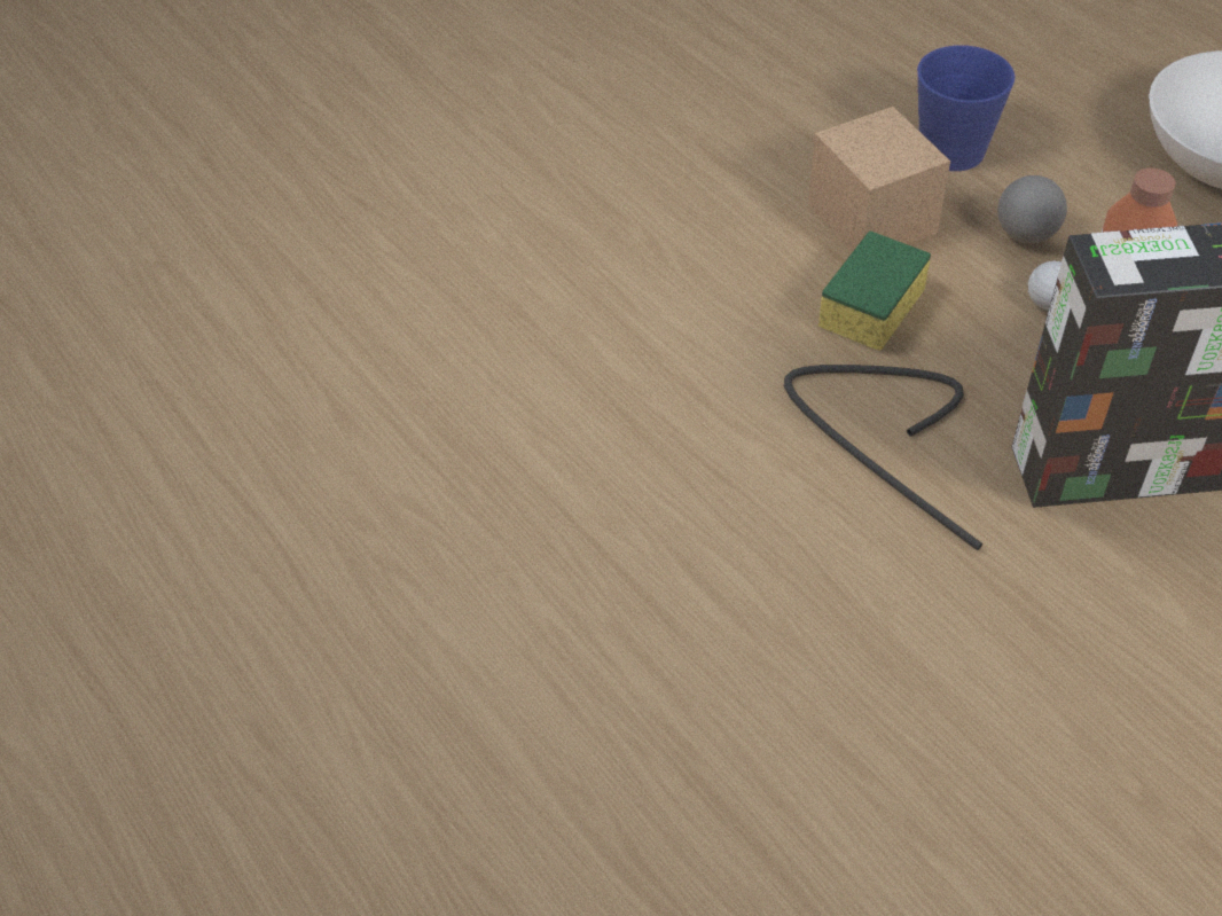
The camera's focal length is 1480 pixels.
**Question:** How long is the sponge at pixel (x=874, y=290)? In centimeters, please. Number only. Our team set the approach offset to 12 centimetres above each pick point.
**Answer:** 9.4

